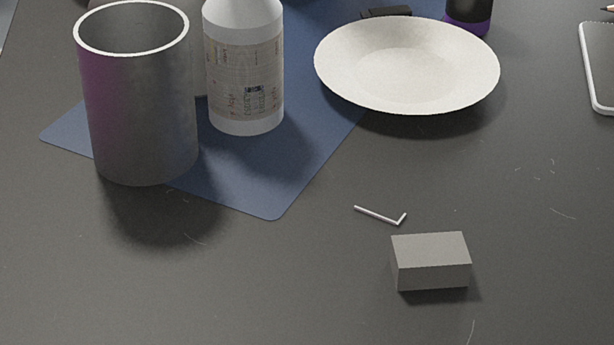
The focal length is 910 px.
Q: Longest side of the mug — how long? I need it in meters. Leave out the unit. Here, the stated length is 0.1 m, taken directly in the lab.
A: 0.1
